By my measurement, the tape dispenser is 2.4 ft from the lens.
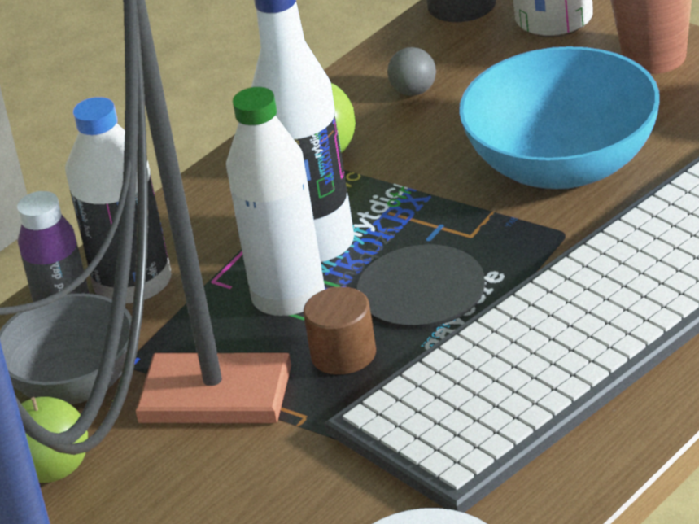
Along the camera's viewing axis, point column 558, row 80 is 6.4 ft out.
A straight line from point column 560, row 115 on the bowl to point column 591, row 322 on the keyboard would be 0.9 ft long.
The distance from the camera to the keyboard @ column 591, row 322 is 5.7 ft.
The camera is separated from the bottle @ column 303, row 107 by 5.8 ft.
